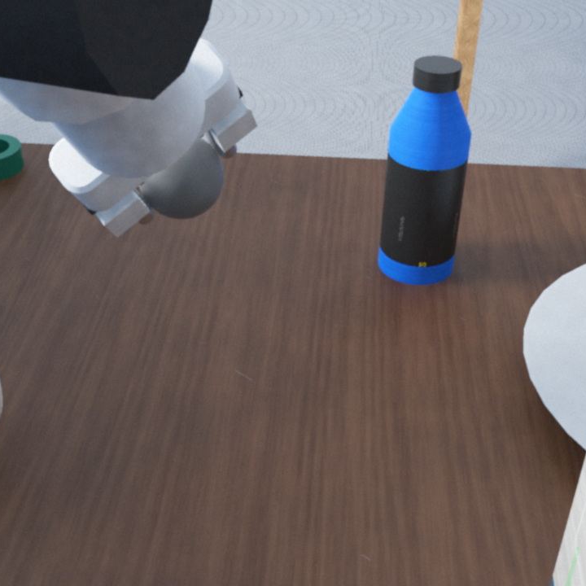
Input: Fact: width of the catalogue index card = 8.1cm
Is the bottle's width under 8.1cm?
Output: yep
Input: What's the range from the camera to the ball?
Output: approx. 45.3cm
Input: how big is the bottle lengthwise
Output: approx. 15.5cm
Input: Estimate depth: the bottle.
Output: approx. 61.3cm
